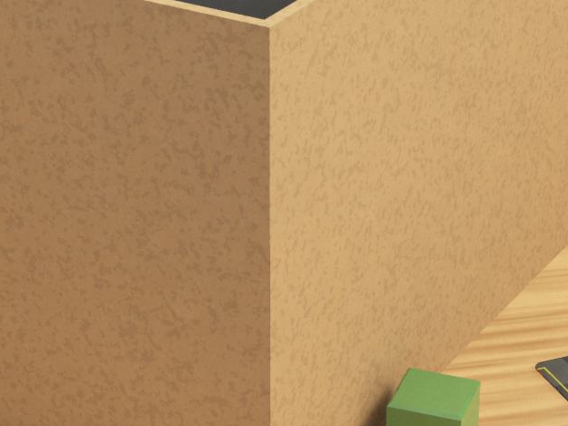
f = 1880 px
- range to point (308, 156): 54.1 centimeters.
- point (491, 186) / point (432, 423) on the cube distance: 10.4 centimeters.
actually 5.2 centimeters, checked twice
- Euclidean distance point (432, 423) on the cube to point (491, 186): 5.2 centimeters.
